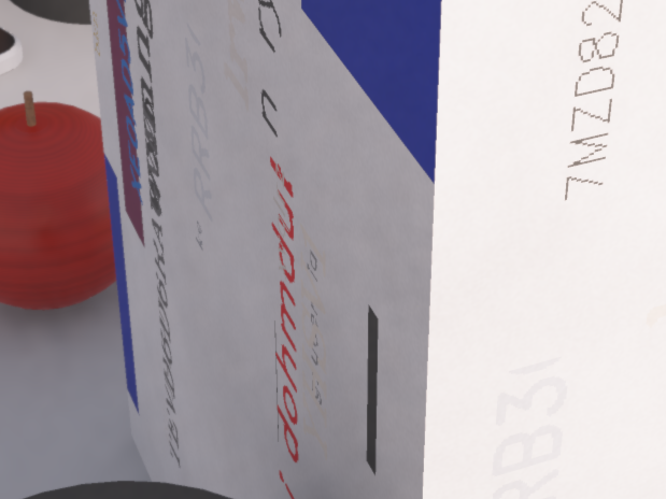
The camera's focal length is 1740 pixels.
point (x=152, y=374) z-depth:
42.4 cm.
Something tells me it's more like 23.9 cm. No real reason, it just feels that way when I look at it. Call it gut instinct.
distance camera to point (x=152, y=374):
42.4 cm.
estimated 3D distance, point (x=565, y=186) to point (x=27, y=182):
28.2 cm.
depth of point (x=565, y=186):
22.1 cm.
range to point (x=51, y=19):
64.8 cm.
